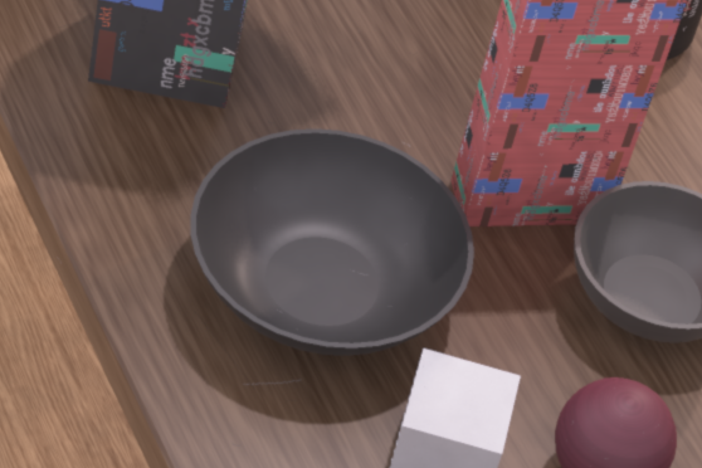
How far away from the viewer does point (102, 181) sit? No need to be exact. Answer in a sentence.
Point (102, 181) sits 1.3 m from the camera.
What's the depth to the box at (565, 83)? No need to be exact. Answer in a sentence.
The z-distance from the camera to the box at (565, 83) is 1.3 m.
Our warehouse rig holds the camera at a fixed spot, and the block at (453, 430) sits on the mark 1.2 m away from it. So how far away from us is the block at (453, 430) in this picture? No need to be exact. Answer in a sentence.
The camera depth at the block at (453, 430) is 1.2 m.
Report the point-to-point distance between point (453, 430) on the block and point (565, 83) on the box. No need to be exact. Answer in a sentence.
The straight-line distance between point (453, 430) on the block and point (565, 83) on the box is 0.2 m.
